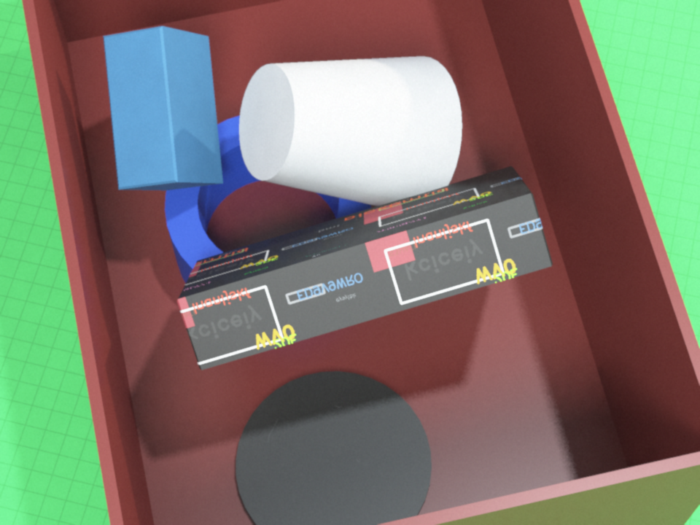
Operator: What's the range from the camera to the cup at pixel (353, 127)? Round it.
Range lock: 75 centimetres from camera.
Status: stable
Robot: 75 centimetres
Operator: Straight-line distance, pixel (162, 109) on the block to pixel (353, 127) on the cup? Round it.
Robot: around 10 centimetres
